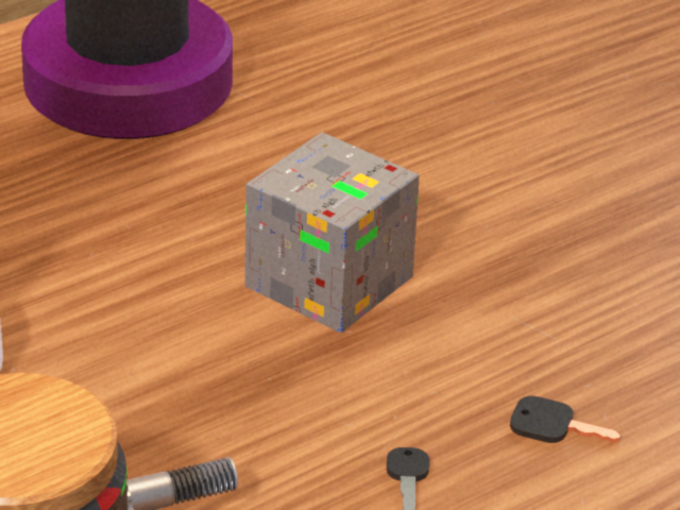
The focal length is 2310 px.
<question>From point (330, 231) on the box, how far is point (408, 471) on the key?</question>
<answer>Roughly 130 millimeters in a straight line.</answer>
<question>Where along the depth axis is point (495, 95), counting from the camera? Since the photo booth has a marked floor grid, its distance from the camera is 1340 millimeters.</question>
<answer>The depth is 1340 millimeters.</answer>
